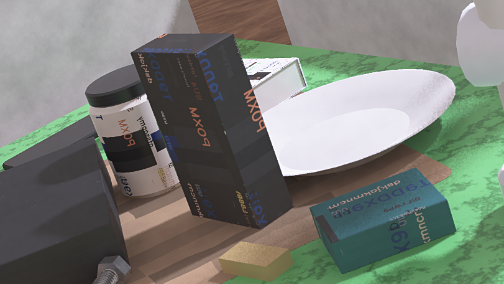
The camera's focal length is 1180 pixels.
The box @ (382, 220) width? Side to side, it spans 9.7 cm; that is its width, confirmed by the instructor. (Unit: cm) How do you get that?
Physical span ~ 9.7 cm (from the question)
No estimate is needed, so the answer is 9.7 cm.
